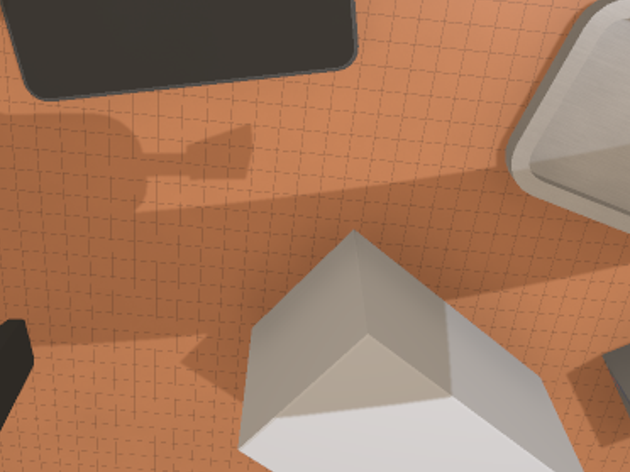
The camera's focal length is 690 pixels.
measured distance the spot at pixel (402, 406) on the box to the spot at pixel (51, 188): 7 inches
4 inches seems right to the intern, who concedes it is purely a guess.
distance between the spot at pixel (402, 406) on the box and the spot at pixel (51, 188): 7 inches
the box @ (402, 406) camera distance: 11 inches
